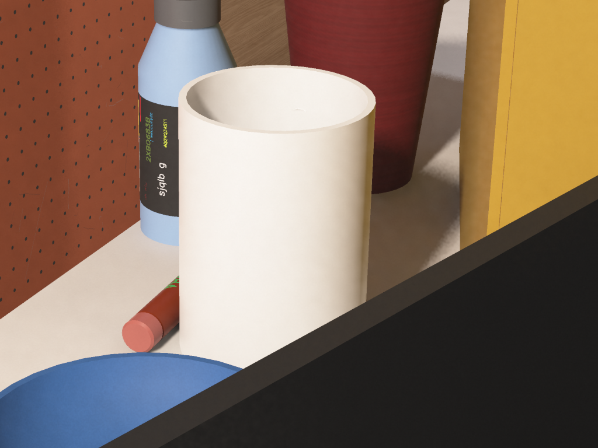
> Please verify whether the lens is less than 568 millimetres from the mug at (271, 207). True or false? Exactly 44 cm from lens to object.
true
